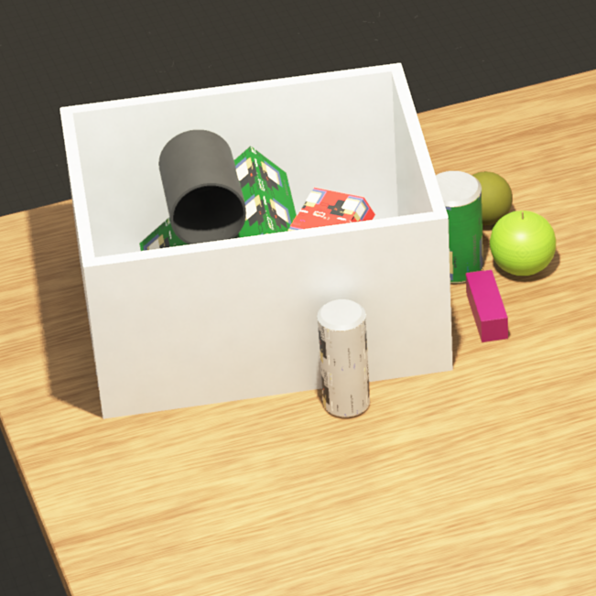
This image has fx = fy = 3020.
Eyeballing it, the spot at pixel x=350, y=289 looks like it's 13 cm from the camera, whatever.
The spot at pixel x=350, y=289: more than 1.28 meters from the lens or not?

yep

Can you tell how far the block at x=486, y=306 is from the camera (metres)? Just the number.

3.47

